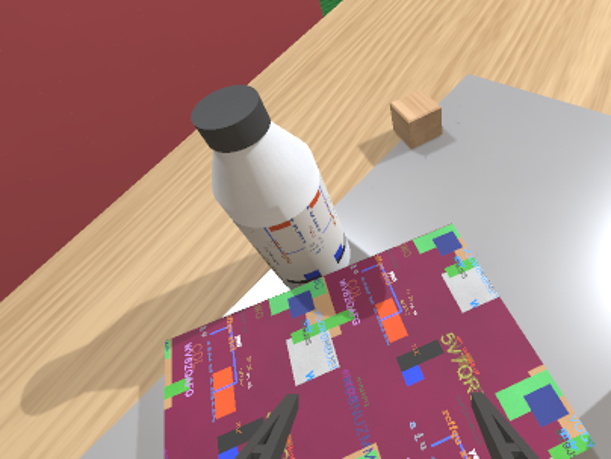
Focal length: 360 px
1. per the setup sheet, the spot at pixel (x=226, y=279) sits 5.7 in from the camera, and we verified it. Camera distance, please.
5.7 in.
